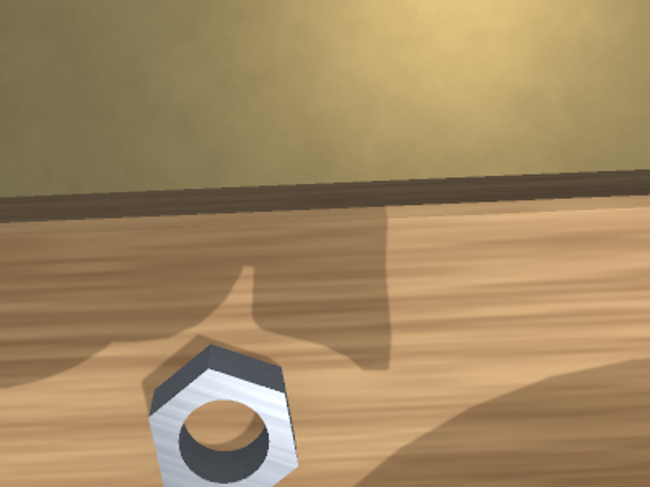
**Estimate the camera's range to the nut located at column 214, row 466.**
196mm.

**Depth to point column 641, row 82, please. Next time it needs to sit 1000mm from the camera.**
1067mm.

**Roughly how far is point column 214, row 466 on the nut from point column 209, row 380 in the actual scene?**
21mm.

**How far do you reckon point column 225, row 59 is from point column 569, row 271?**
861mm.

